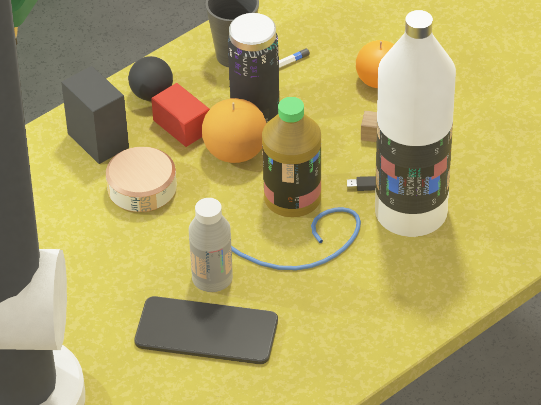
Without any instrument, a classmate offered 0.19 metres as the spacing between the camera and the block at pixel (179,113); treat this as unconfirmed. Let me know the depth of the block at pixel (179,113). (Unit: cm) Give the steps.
Real size: about 7.3 cm
Edge pixels: (157, 94), (201, 131)
Size in the image = sqrt((201 - 157)^2 + (131 - 94)^2) = 57 px
Focal length: about 2180 px
Depth = focal length * real size / size in the image = 2180 * 7.3 / 57 = 279.2 cm
